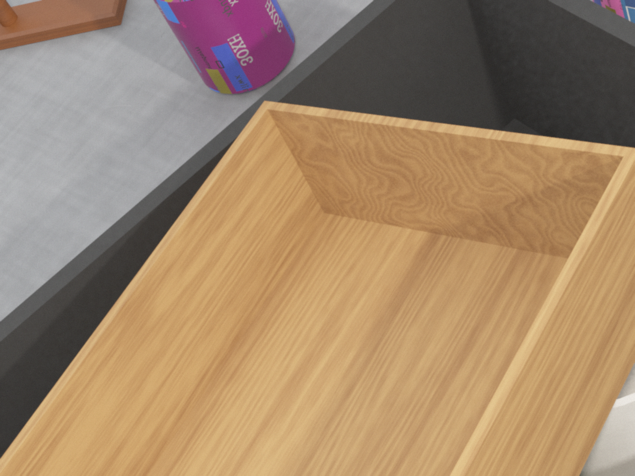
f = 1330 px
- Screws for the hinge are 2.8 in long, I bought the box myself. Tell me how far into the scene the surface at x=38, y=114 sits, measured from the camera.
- Approximately 32.3 in.
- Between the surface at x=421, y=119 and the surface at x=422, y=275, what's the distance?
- Straight line: 4.8 in.
